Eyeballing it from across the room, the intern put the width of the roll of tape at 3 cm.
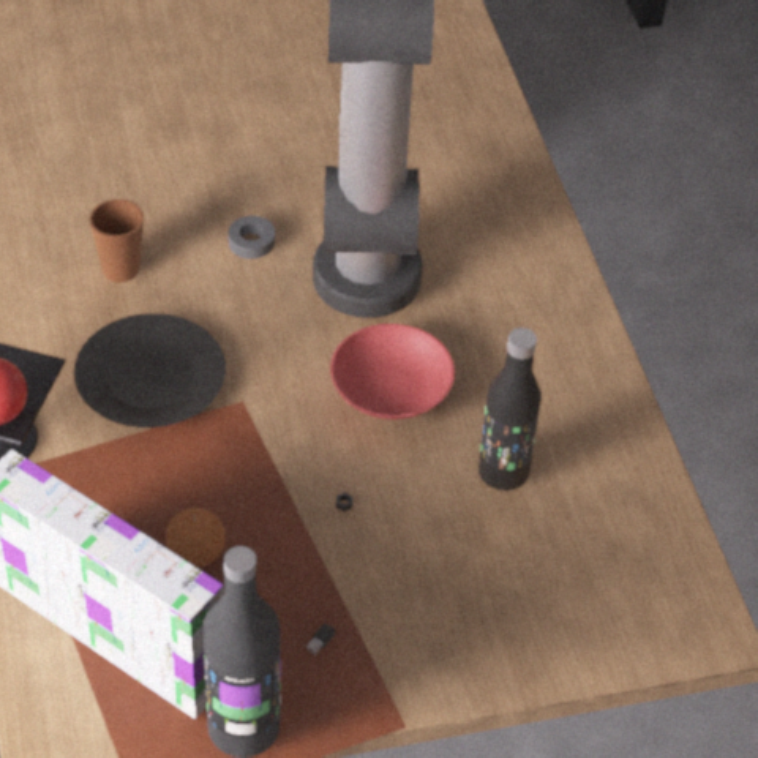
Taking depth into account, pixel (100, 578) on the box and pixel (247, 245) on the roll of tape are 64 cm apart.
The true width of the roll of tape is 6 cm.
